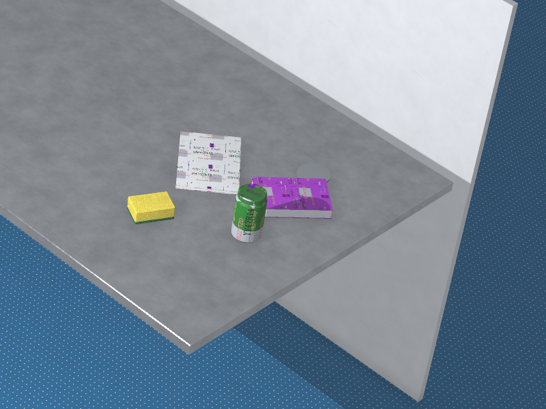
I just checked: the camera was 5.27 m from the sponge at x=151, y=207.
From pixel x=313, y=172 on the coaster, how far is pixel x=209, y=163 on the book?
0.32 m
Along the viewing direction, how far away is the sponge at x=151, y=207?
5.27 m
